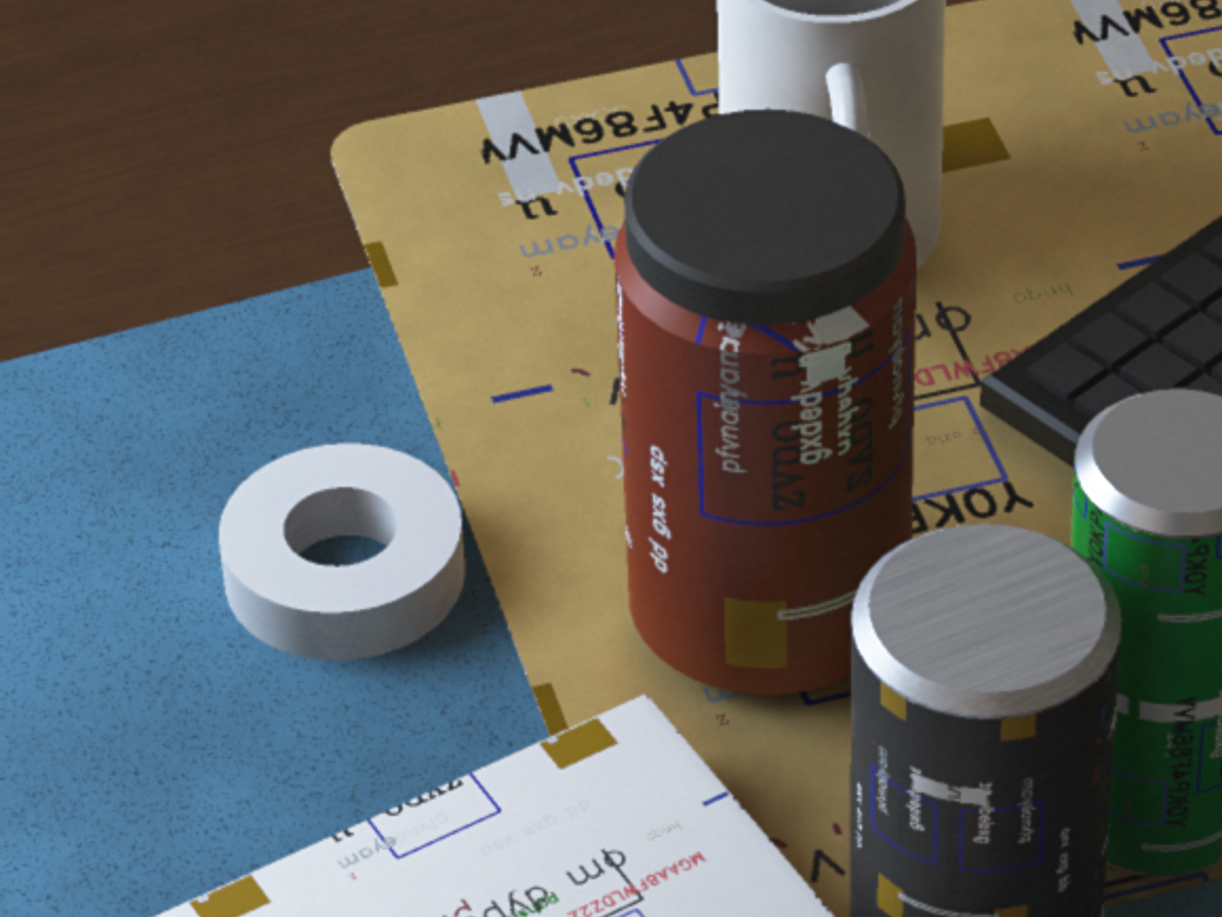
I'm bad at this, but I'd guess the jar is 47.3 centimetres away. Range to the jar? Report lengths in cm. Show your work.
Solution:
Physical size ≈ 16.3 cm
Opposite edges: (764, 110), (764, 694)
Apparent size = 694 − 110 = 584 px
Focal length ≈ 4670 px
Depth = focal length × physical size / apparent size = 4670 × 16.3 / 584 = 130.3 cm
